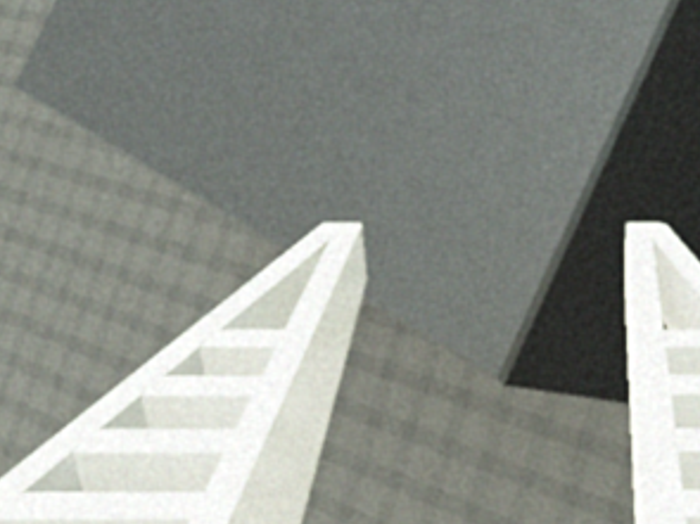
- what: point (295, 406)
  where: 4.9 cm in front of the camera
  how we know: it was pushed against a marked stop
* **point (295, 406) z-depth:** 4.9 cm
